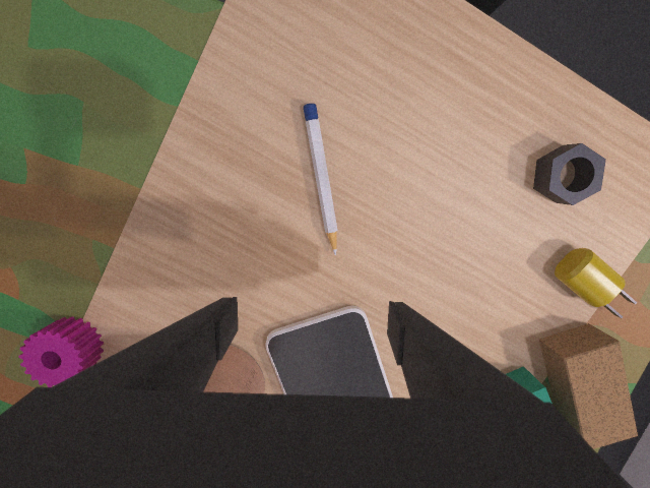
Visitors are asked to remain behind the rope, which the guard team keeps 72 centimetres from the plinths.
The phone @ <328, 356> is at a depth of 24.8 centimetres.
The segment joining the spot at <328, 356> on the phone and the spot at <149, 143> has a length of 18.2 centimetres.
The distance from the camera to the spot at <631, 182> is 23.5 centimetres.
